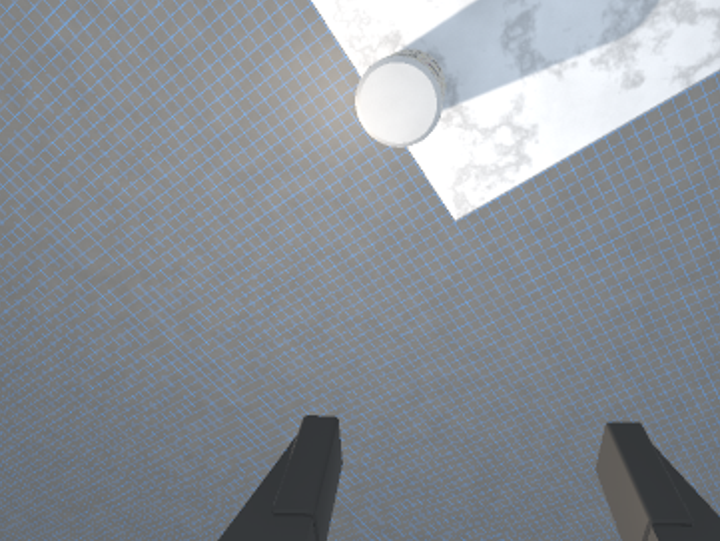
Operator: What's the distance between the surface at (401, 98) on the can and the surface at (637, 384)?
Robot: ~1274 mm
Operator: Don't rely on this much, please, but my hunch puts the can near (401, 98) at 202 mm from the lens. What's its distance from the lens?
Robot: ~353 mm
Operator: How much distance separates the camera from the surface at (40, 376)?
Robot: ~1658 mm
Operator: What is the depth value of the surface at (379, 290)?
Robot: ~1290 mm
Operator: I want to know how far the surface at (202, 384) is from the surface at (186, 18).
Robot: ~1016 mm
